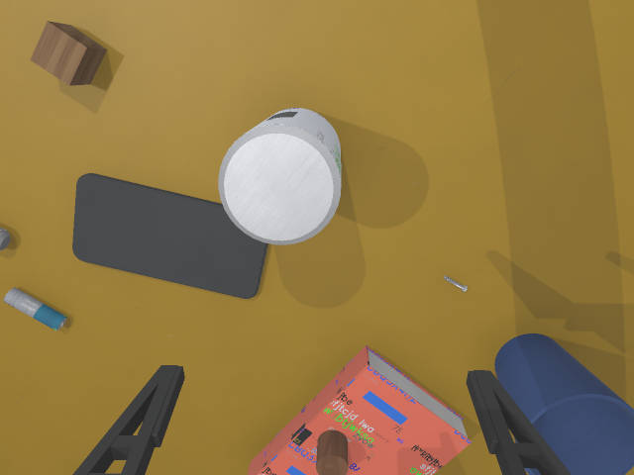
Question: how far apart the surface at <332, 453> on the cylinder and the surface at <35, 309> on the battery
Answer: I'd say 11in.

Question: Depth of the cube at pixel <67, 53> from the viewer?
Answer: 12.8in.

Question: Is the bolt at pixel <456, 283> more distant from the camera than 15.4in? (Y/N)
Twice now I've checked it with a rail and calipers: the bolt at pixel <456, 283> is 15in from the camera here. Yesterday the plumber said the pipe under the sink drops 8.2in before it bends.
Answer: N.

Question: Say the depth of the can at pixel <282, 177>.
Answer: 9.6in from the camera.

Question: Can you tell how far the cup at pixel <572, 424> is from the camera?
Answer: That's 14.5in.

